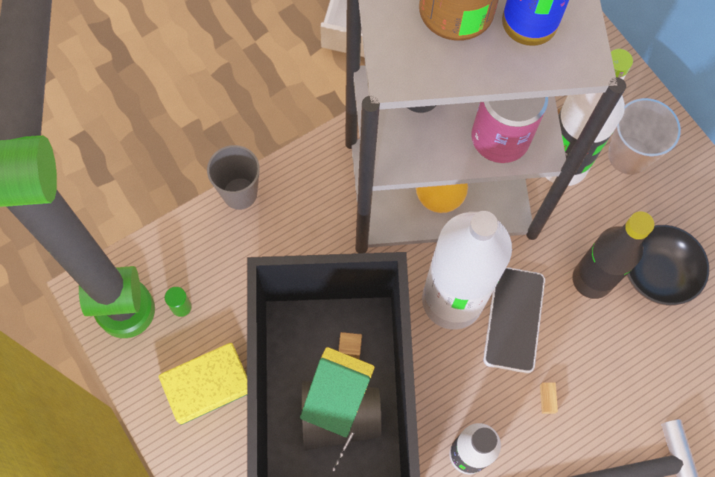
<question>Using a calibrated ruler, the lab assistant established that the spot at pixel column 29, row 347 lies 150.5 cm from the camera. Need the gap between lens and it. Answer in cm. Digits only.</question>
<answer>150.5</answer>
